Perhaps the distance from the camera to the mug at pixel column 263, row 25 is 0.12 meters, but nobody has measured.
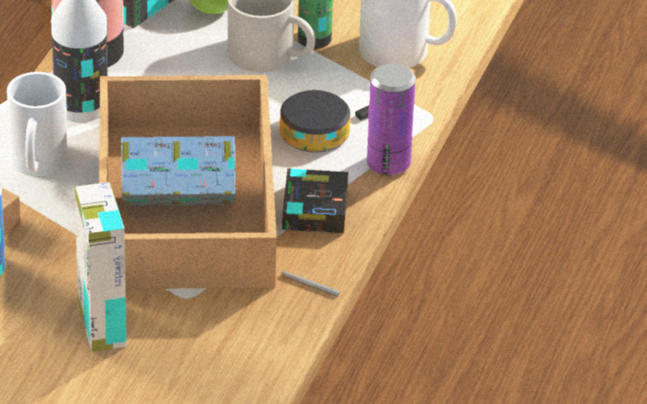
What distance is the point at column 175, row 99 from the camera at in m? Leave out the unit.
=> 3.84
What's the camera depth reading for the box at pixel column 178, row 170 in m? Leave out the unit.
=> 3.69
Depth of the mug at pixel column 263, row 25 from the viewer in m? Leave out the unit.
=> 3.91
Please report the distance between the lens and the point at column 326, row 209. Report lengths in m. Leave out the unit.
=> 3.72
